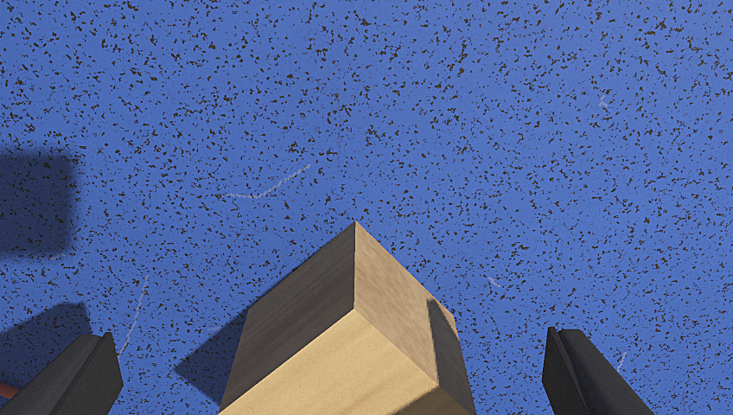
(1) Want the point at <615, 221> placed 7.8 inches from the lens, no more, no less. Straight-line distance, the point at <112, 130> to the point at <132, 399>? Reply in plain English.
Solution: The point at <112, 130> and the point at <132, 399> are 3.6 inches apart.
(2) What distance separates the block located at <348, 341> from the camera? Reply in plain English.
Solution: In camera coordinates, the block located at <348, 341> has a depth of 5.3 inches.
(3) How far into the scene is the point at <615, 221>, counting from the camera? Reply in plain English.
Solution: In camera coordinates, the point at <615, 221> has a depth of 6.7 inches.
